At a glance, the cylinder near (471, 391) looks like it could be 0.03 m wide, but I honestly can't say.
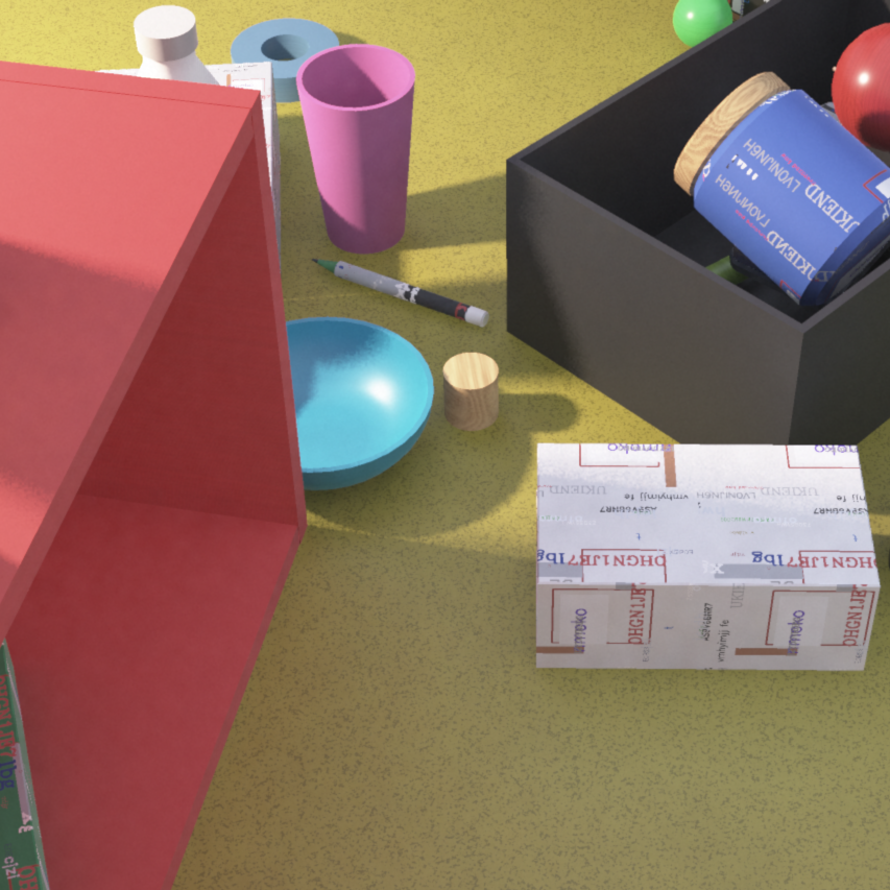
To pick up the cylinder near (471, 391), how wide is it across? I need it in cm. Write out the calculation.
Depth ≈ 104.5 cm
Edge pixels: (443, 391), (498, 391)
Size in pixels = 498 − 443 = 55 px
Focal length ≈ 1950 px
Physical size = depth × size in pixels ÷ focal length = 104.5 × 55 ÷ 1950 = 2.9 cm
